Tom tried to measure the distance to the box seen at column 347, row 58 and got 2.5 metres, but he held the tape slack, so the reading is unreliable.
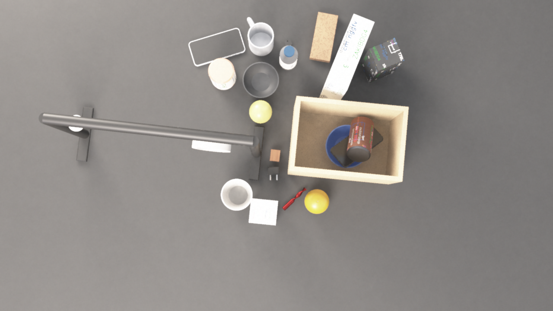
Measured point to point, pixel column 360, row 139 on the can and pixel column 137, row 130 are 0.61 metres apart.
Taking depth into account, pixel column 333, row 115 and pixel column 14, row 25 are 0.99 metres apart.
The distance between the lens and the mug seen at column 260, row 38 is 2.13 metres.
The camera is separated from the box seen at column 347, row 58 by 1.85 metres.
